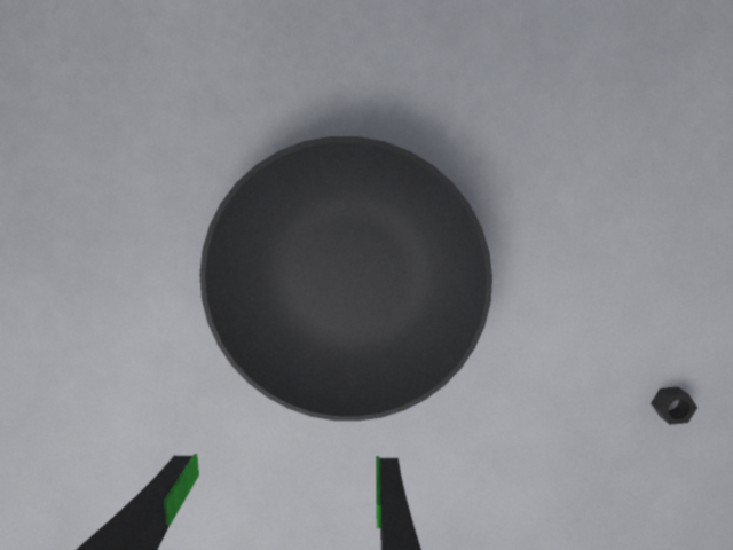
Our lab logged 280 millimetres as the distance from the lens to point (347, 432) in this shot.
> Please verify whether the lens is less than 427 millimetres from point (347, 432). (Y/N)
Y
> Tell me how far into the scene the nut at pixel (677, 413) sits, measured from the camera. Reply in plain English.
It's 266 millimetres away.
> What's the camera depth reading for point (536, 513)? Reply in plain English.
The depth is 289 millimetres.
